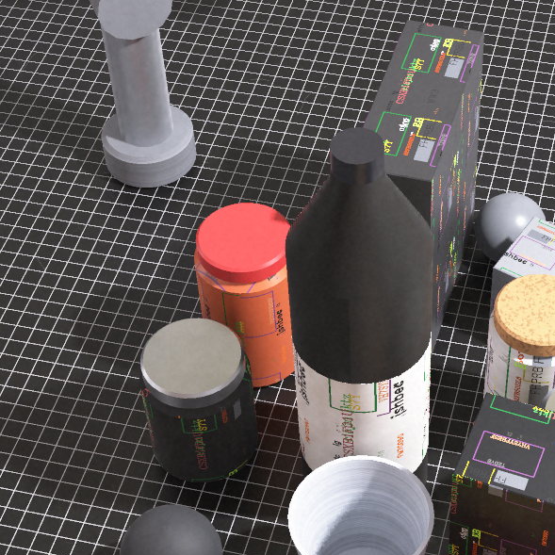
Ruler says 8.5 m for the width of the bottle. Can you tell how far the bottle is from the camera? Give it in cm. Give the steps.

8.5 m can't be right, so I'll go by the picture.
True size ≈ 8.5 cm
Edge pixels: (290, 303), (431, 307)
Size in pixels = √((431 − 290)² + (307 − 303)²) = 141 px
Focal length ≈ 1480 px
Depth = focal length × true size / size in pixels = 1480 × 8.5 / 141 = 89.2 cm
